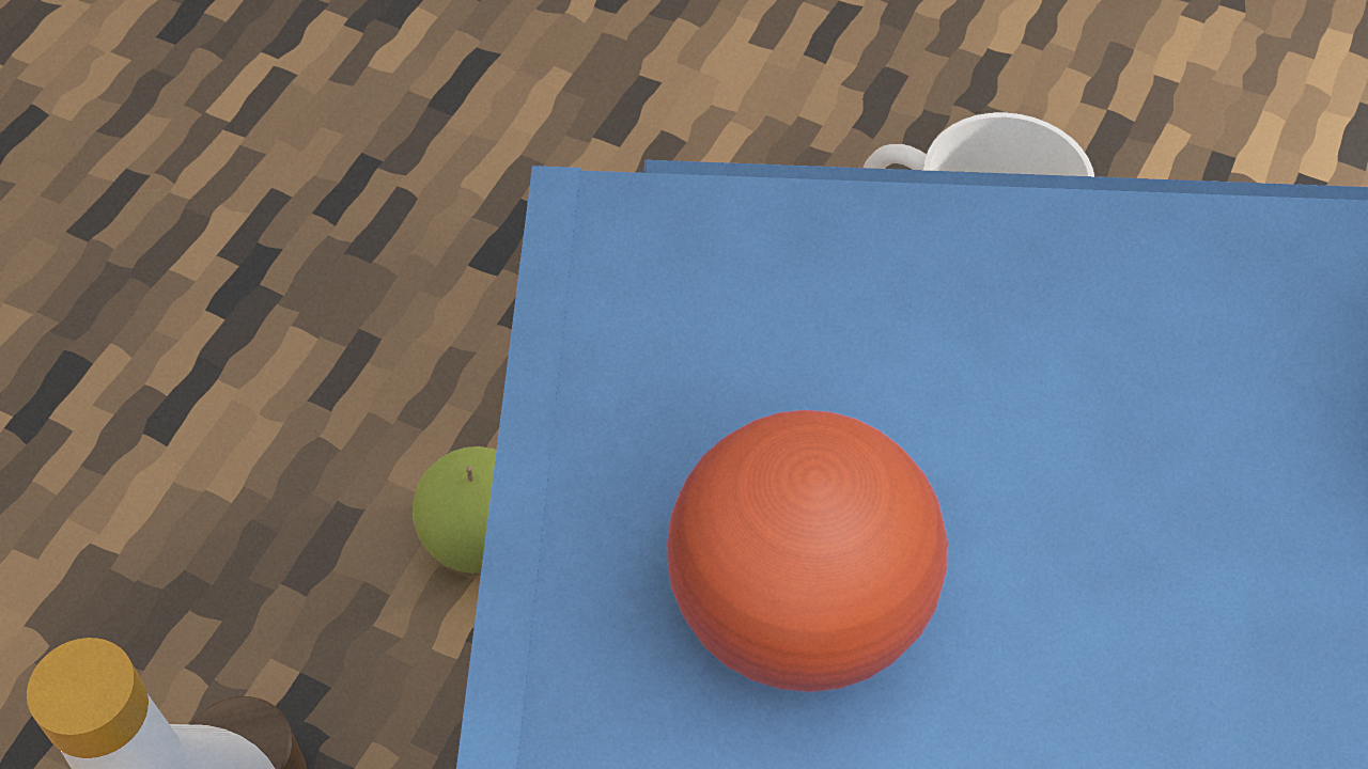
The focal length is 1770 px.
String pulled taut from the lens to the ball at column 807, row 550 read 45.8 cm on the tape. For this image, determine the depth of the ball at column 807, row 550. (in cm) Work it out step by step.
Depth ≈ 45.8 cm (as stated)
There's nothing to calculate: the depth is 45.8 cm.
